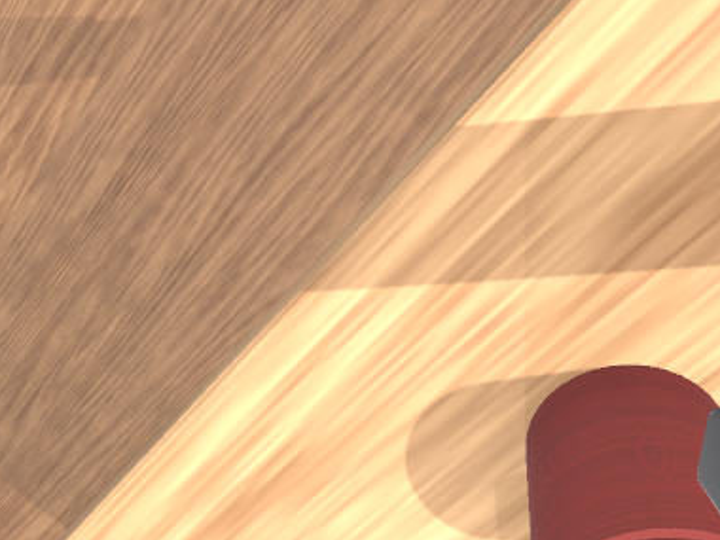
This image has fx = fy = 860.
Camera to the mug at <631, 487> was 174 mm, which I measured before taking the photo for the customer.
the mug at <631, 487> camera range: 174 mm
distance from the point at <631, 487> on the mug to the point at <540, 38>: 97 mm
